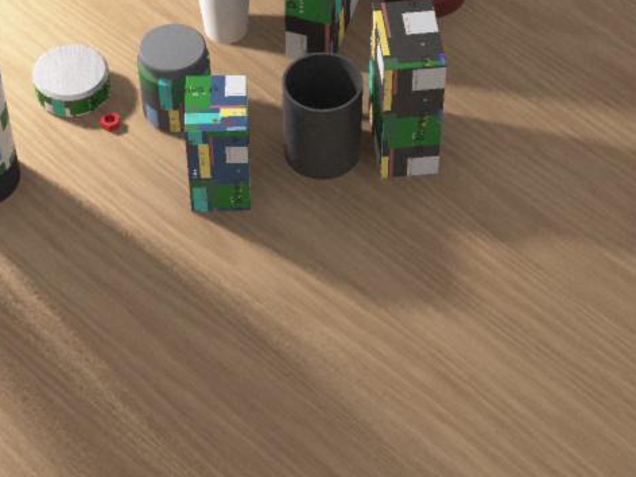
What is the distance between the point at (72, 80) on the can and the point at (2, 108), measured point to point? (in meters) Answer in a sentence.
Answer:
In the real scene, the point at (72, 80) on the can and the point at (2, 108) are separated by 0.16 m, point to point.
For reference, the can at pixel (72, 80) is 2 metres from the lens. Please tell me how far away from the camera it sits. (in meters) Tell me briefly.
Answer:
The depth of the can at pixel (72, 80) is 2 m.
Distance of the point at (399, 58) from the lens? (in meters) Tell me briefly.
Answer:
The depth at the point at (399, 58) is 1.84 m.
